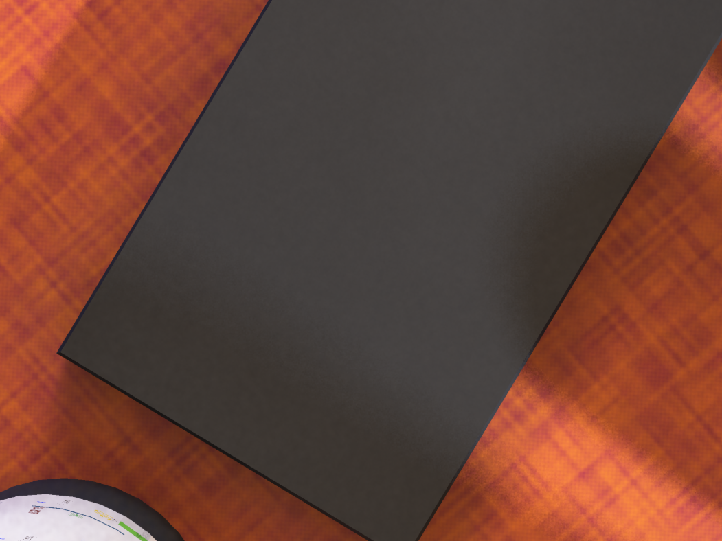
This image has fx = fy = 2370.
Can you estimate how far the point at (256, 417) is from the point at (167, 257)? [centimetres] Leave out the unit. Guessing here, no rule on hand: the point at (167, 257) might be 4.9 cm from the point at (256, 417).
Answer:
4.4
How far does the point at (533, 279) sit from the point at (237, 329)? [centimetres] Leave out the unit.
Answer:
7.2
